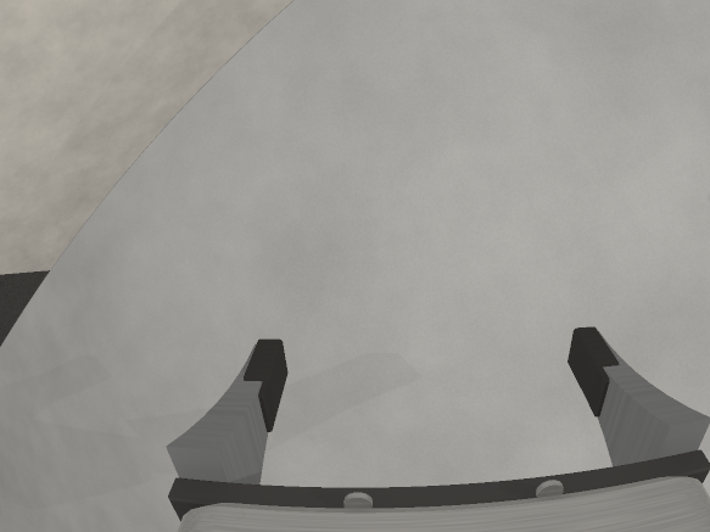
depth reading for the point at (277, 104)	7.4 inches.
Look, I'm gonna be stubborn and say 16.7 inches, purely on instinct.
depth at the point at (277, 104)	7.4 inches.
